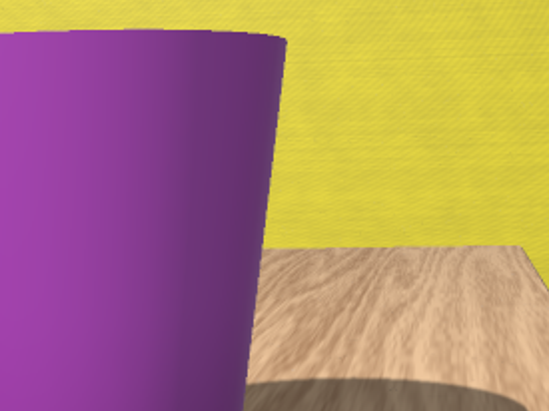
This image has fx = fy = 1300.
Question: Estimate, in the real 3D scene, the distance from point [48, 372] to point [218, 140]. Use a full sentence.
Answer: A string stretched from point [48, 372] to point [218, 140] would measure 5 centimetres.

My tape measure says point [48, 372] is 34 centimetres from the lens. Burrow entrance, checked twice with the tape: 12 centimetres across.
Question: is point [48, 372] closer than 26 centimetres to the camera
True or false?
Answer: False.

